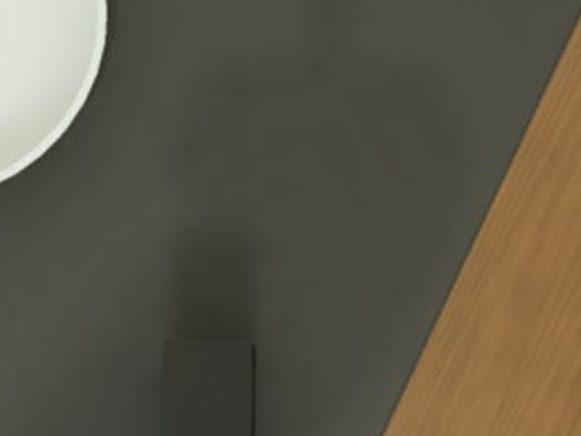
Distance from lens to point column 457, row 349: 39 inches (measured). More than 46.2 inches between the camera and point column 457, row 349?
Nope
